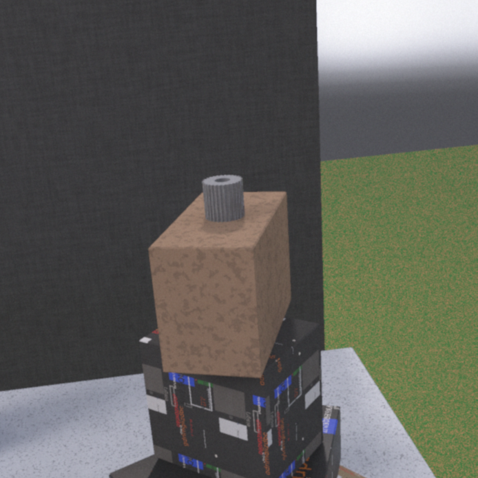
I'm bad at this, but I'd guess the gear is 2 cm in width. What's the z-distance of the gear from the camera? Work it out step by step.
True span ≈ 2.2 cm
Opposite edges: (204, 200), (243, 196)
Span in pixels = √((243 − 204)² + (200 − 196)²) = 39 px
Focal length ≈ 720 px
Depth = focal length × true span / span in pixels = 720 × 2.2 / 39 = 40.6 cm
